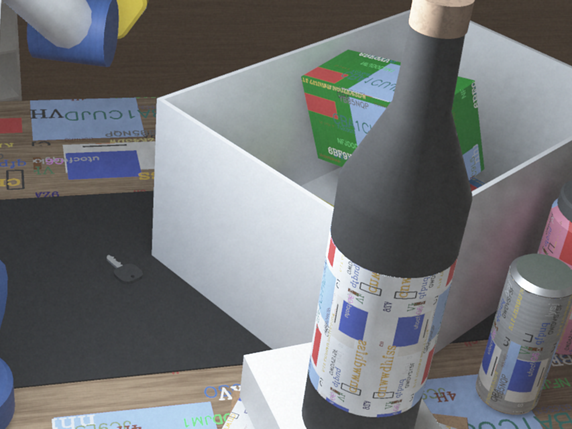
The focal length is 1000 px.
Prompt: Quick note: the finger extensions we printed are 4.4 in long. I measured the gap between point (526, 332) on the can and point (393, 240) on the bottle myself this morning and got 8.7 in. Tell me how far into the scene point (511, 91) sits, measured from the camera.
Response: It's 32.6 in away.

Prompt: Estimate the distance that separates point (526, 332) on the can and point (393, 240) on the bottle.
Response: It comes to 8.7 in.

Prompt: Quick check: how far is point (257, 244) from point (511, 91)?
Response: I get 11.7 in.

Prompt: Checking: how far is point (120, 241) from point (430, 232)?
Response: Straight line: 15.2 in.

